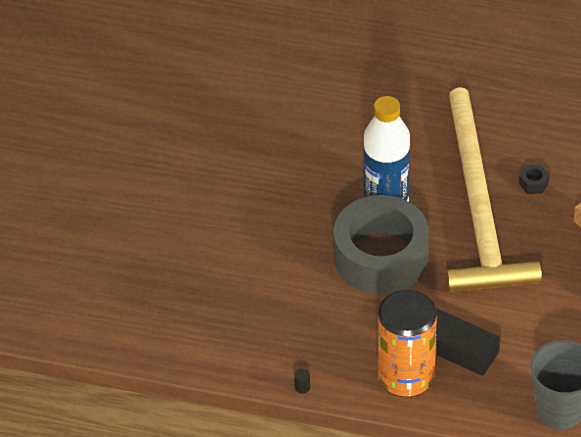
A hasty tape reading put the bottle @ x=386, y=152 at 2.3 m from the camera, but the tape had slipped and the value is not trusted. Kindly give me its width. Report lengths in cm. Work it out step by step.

Depth ≈ 318.9 cm
Edge pixels: (364, 148), (409, 148)
Span in the image = 409 - 364 = 45 px
Focal length ≈ 2700 px
True span = depth * span in the image / focal length = 318.9 * 45 / 2700 = 5.3 cm
